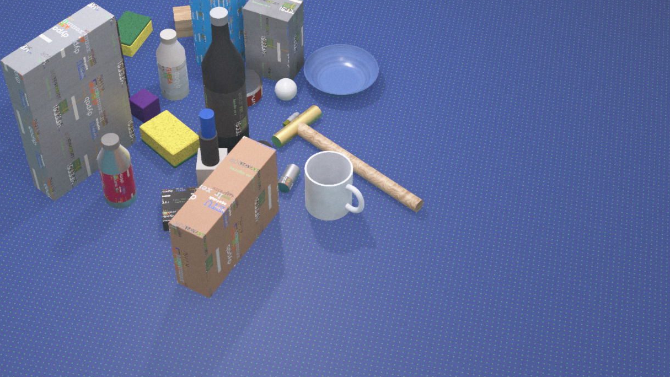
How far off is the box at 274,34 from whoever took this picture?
Close to 2.16 meters.
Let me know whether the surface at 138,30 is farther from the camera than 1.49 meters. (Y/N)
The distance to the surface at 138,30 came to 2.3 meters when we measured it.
Y.
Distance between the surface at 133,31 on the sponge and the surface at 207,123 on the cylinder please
Straight line: 0.44 meters.
